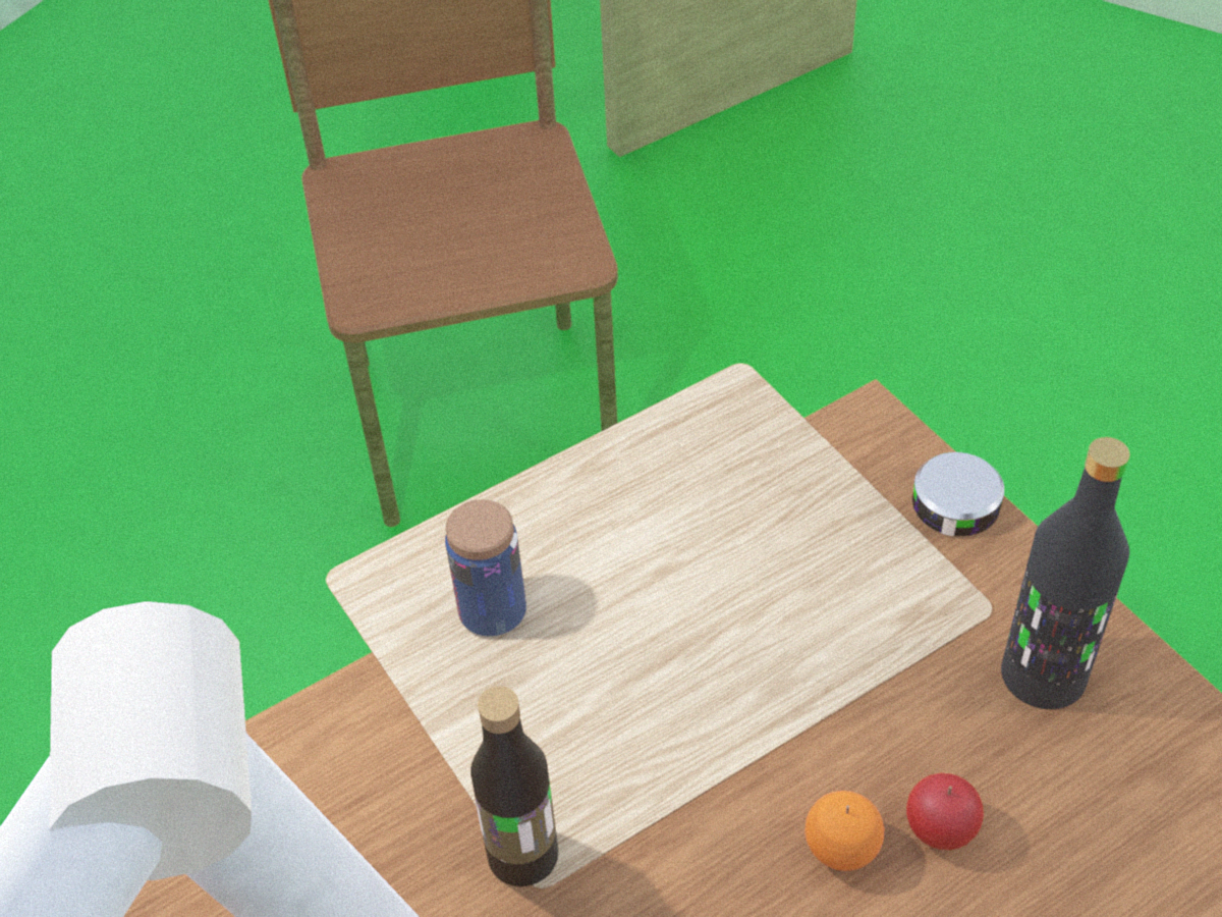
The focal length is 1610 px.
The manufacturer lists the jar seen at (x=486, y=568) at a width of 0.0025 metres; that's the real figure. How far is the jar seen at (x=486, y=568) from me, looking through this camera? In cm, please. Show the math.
0.0025 metres can't be right, so I'll go by the picture.
Real size ≈ 6.3 cm
Endpoints: (450, 572), (520, 562)
Size in pixels = √((520 - 450)² + (572 - 562)²) = 71 px
Distance from the camera = focal length × real size / size in pixels = 1610 × 6.3 / 71 = 142.9 cm
